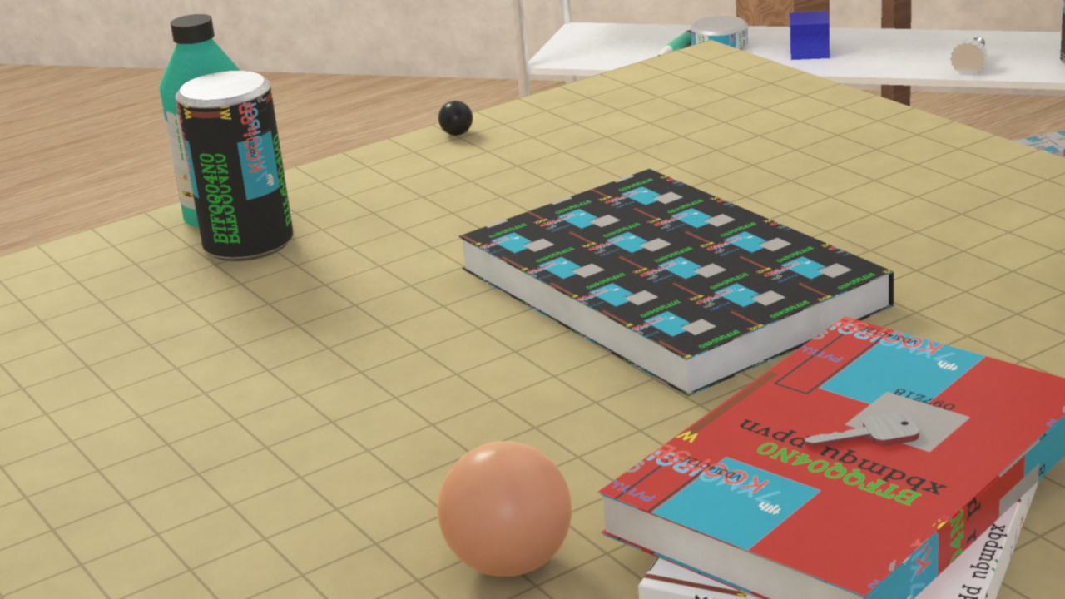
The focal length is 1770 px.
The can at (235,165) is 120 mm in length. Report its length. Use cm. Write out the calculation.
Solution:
Physical size ≈ 12.0 cm (given)
No estimate is needed, so the answer is 12.0 cm.
